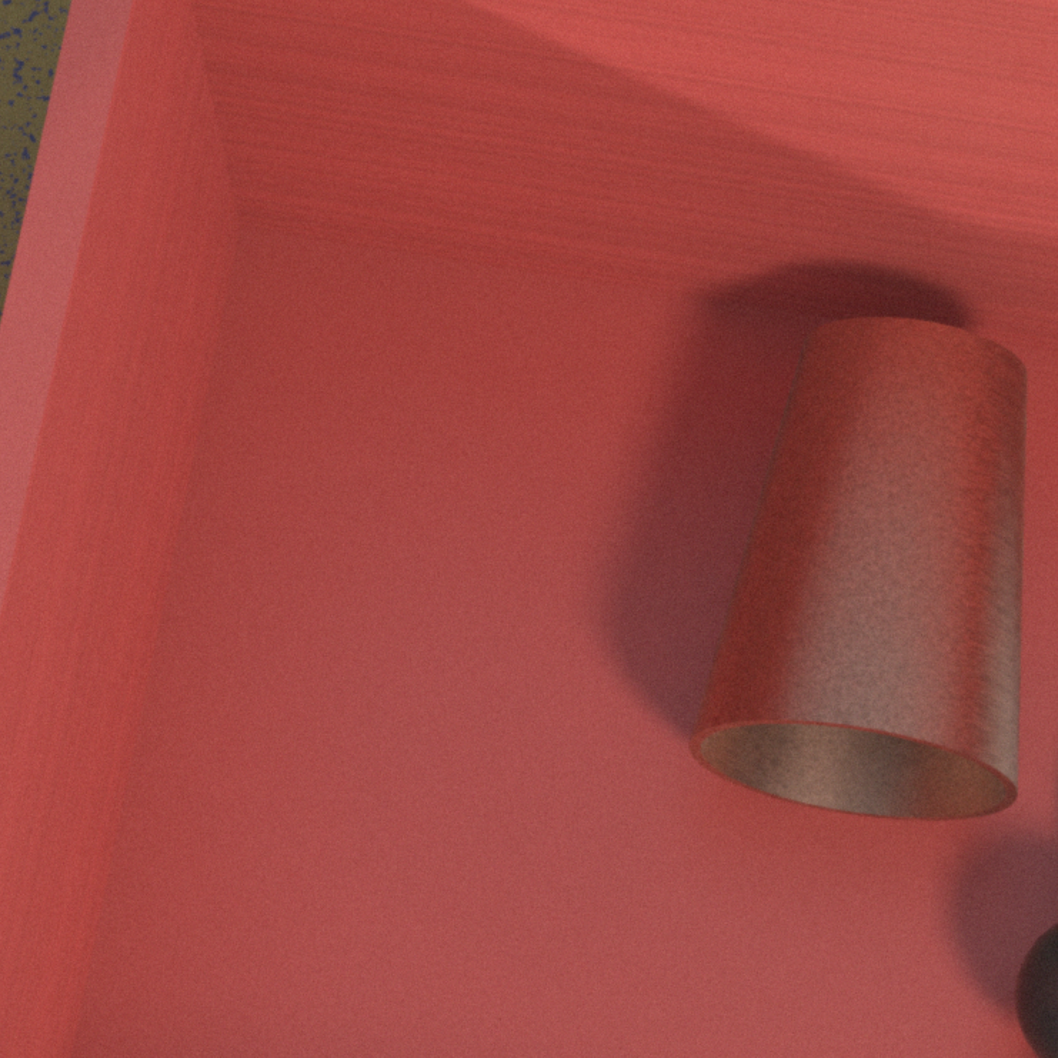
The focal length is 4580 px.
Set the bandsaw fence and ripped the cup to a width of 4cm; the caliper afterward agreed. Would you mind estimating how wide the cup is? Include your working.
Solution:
True size ≈ 4.0 cm (given)
Answer: 4.0 cm
